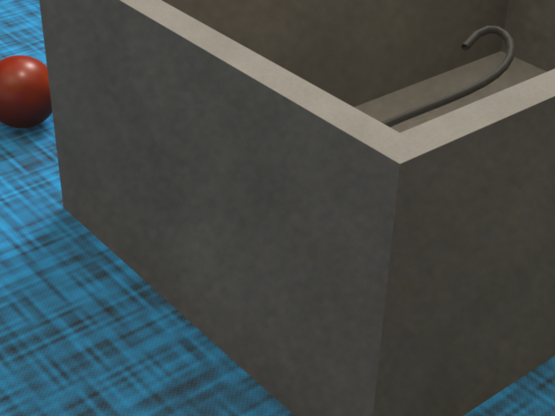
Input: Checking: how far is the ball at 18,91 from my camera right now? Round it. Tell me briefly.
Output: It's roughly 0.48m from the lens.
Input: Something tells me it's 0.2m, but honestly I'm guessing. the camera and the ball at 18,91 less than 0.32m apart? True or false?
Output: false
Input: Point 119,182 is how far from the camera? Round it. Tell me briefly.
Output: It's 0.39m away.
